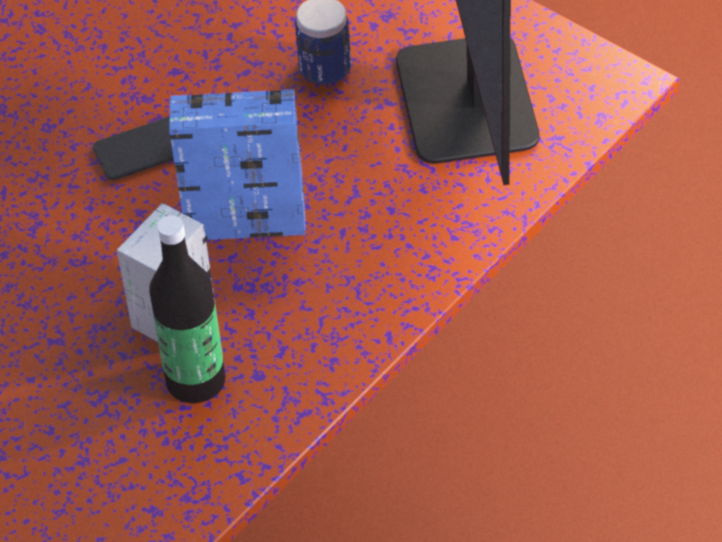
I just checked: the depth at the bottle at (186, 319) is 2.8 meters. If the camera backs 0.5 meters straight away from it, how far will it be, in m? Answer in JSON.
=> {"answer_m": 3.3}
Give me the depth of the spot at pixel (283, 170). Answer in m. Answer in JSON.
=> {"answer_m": 3}
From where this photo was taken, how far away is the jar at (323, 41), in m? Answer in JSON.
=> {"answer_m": 3.2}
